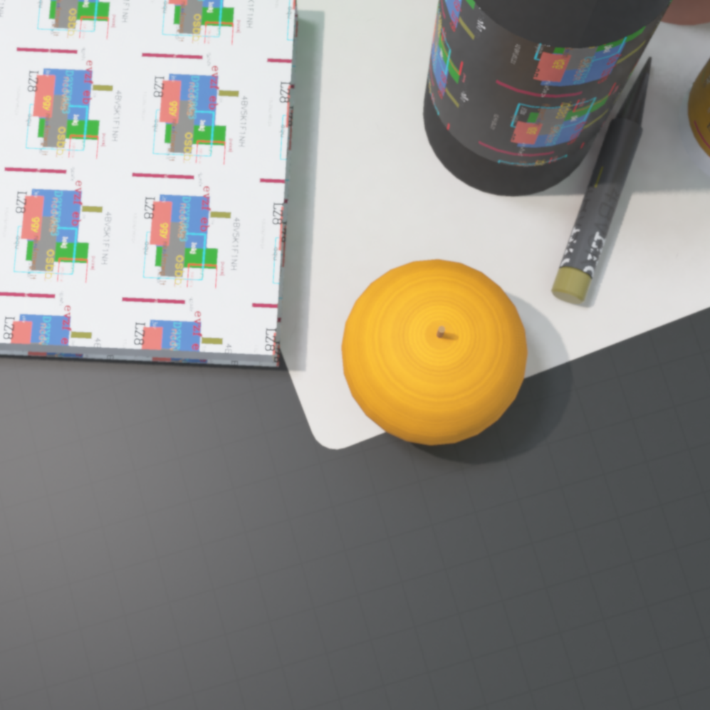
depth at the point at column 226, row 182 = 50.2 cm
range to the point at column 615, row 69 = 41 cm
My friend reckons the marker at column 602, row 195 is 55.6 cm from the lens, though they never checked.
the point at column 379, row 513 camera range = 50.6 cm
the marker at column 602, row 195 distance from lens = 51.5 cm
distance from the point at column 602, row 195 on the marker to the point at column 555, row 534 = 14.2 cm
